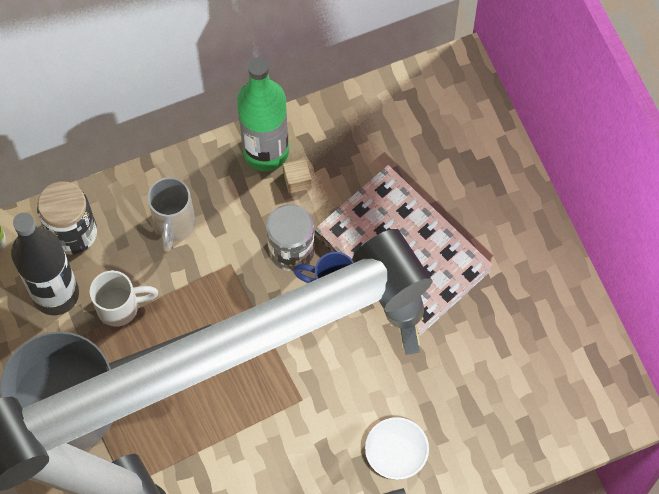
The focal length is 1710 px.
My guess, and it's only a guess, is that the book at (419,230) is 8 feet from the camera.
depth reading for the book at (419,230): 9 feet
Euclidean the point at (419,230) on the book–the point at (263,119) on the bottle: 1 foot
